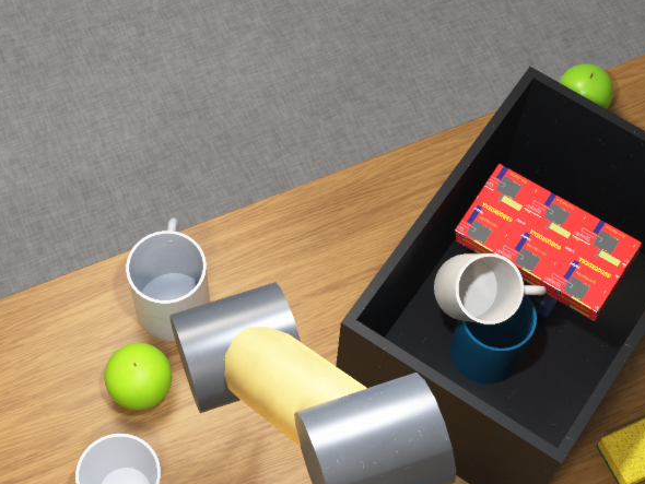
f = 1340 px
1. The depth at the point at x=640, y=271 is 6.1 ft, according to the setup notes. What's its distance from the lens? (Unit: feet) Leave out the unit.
6.1
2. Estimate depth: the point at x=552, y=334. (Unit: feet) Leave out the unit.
6
